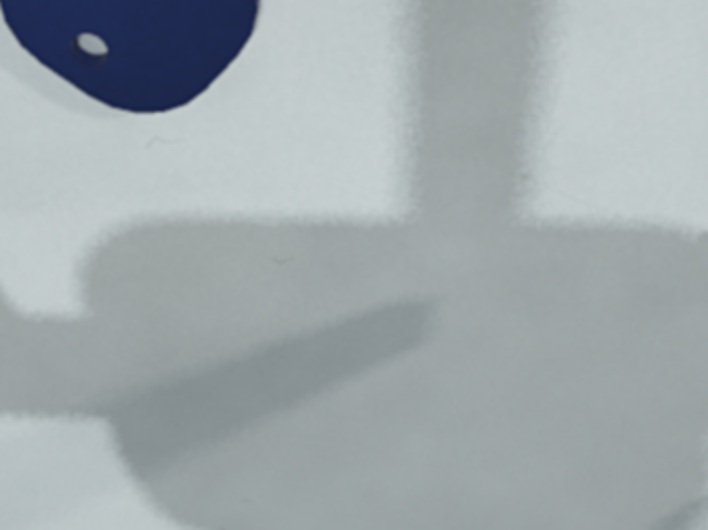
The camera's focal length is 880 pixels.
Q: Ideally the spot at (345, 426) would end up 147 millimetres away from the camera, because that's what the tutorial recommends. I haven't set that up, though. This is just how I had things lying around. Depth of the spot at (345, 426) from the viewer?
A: 143 millimetres
